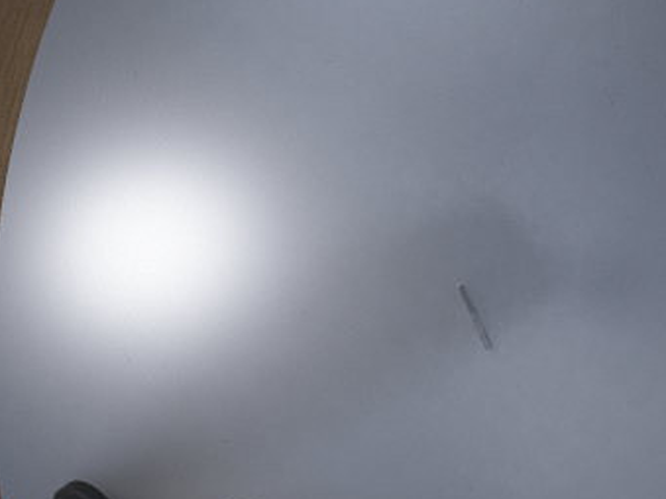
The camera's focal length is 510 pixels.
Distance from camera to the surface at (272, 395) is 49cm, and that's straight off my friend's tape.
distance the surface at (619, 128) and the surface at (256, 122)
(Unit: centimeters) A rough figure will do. 33cm
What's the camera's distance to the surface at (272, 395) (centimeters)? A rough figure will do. 49cm
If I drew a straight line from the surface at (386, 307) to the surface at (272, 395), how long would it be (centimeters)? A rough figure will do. 15cm
